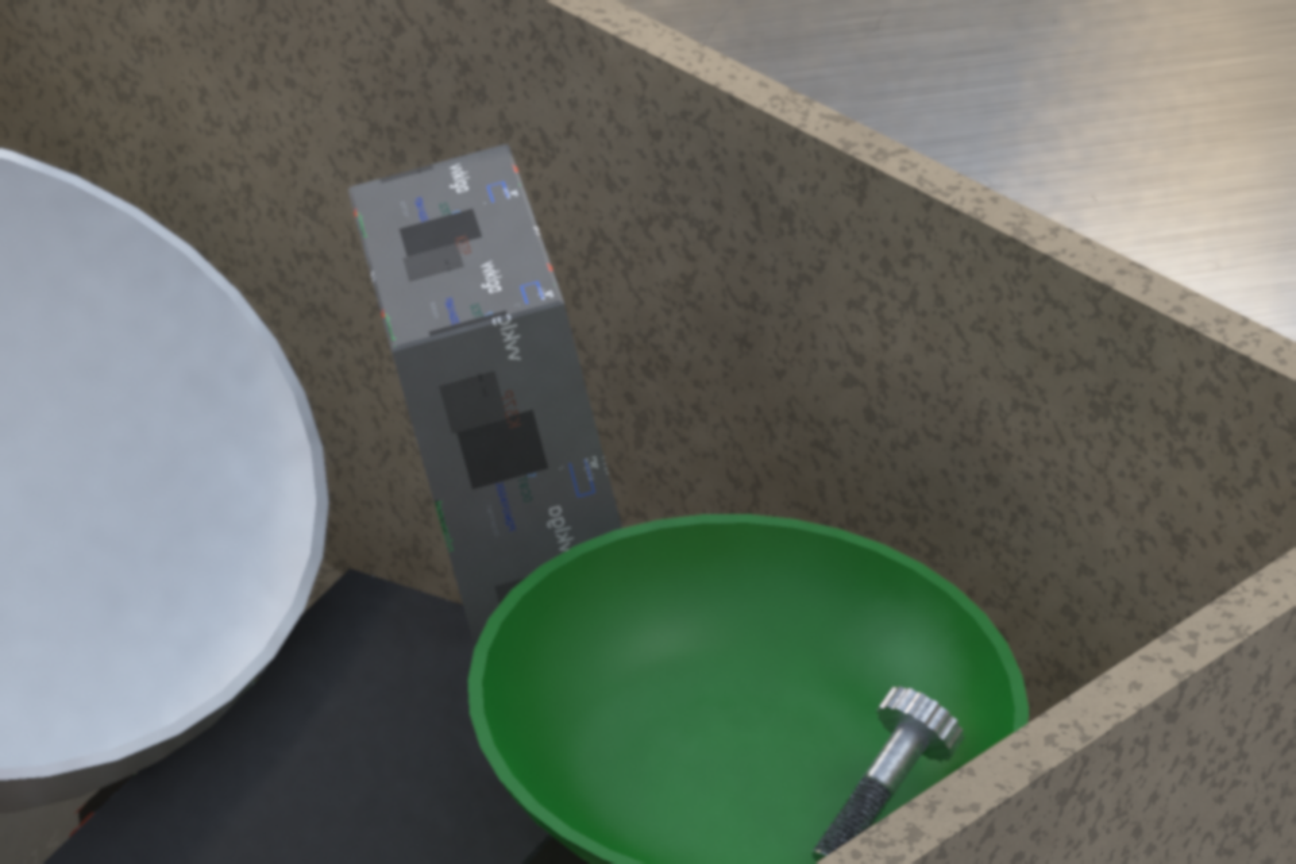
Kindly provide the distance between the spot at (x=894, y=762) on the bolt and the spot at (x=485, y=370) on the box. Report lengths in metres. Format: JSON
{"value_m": 0.129}
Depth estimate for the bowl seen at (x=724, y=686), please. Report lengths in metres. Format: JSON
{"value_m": 1.021}
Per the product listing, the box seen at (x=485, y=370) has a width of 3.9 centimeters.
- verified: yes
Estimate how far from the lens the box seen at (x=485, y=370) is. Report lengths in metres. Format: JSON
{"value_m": 1.005}
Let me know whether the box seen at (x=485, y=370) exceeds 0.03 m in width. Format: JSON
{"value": true}
